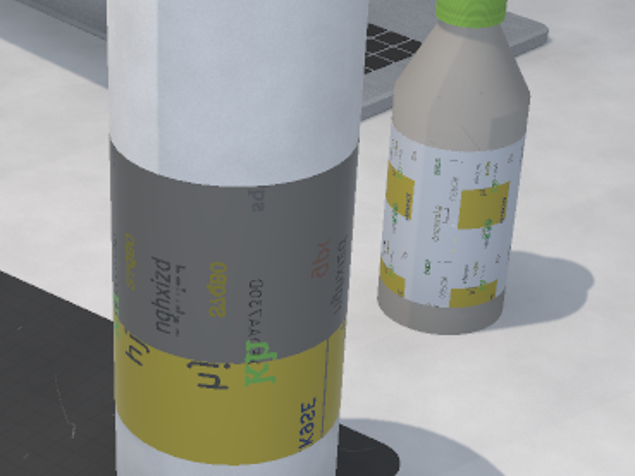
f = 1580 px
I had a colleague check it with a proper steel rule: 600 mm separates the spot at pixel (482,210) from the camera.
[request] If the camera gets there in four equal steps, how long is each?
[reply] 150 mm.
